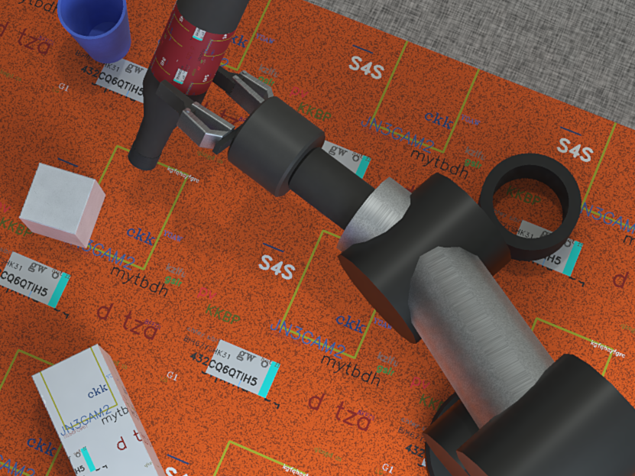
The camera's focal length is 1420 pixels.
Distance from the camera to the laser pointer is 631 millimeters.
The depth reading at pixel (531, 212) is 1464 millimeters.
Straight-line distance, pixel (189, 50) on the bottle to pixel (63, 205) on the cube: 228 millimeters.
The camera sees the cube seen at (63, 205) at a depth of 1421 millimeters.
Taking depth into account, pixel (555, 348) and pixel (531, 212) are 143 millimeters apart.
